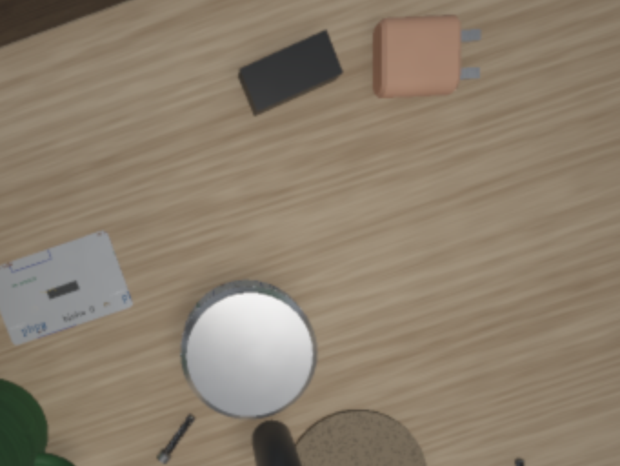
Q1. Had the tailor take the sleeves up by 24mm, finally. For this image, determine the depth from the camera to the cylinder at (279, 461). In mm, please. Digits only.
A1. 313

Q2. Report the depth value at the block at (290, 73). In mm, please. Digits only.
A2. 337

